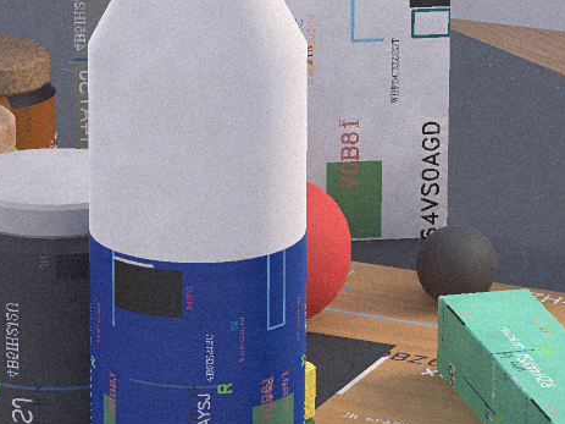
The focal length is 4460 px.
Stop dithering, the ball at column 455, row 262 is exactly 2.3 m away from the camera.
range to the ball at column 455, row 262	2.3 m
